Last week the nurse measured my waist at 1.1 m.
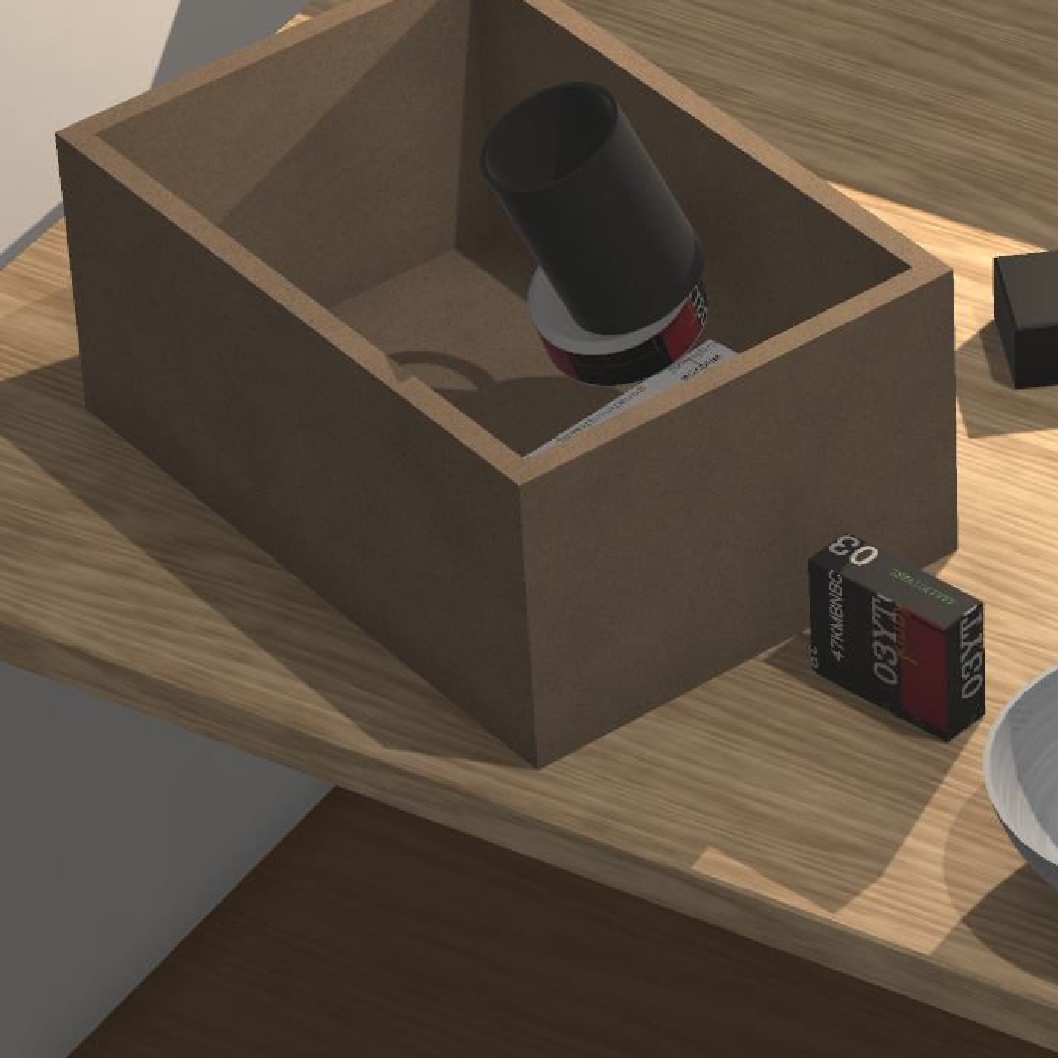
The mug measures 0.07 m across.
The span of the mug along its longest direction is 0.12 m.
